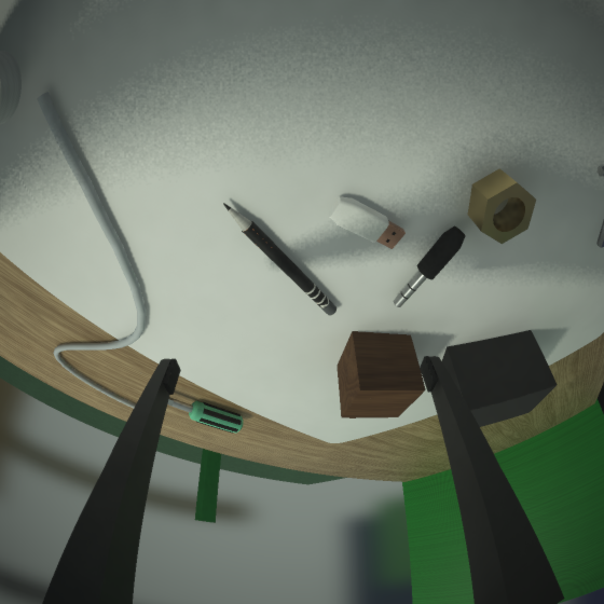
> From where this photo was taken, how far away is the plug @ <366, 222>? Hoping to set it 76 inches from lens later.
In camera coordinates, the plug @ <366, 222> has a depth of 5.4 inches.
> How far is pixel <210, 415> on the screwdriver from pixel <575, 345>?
The straight-line distance between pixel <210, 415> on the screwdriver and pixel <575, 345> is 17.1 inches.
